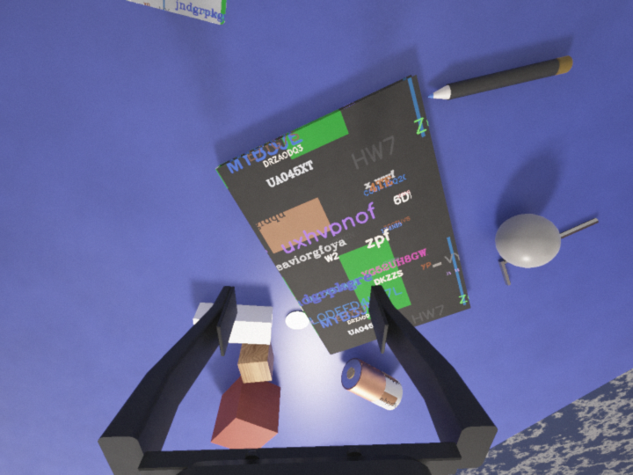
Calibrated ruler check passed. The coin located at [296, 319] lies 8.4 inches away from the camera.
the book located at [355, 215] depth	6.6 inches.
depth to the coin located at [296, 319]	8.4 inches.
